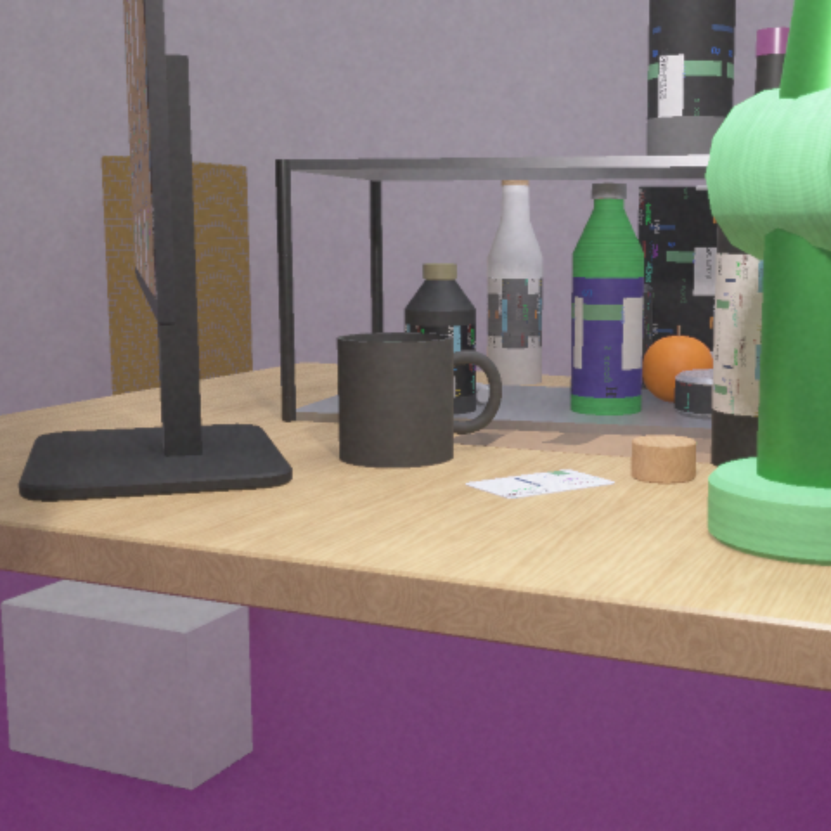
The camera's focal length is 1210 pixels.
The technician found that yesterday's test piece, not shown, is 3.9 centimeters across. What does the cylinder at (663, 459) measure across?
Around 4.1 centimeters.
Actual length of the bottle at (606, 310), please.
Around 19.6 centimeters.
